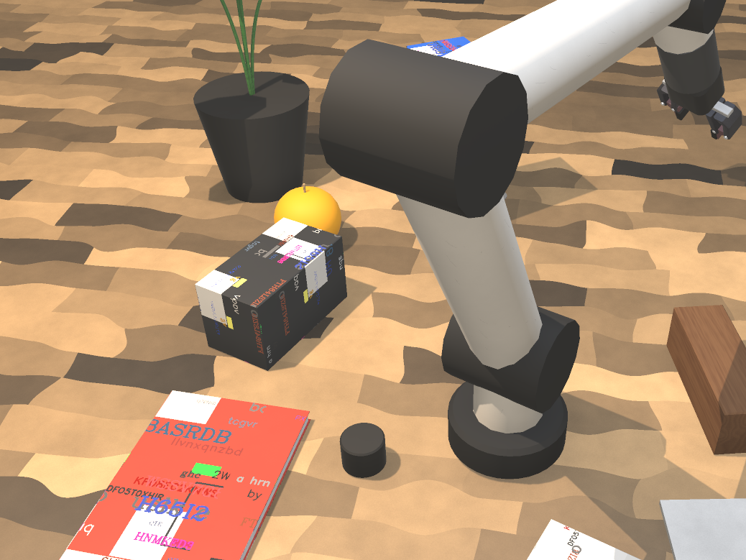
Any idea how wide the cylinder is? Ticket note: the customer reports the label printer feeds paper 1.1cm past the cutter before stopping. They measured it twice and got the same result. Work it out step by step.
Depth ≈ 69.5 cm
Opposite edges: (340, 451), (385, 448)
Size in pixels = sqrt((385 - 340)^2 + (451 - 448)^2) = 45 px
Focal length ≈ 860 px
Actual size = depth * size in pixels / focal length = 69.5 * 45 / 860 = 3.6 cm
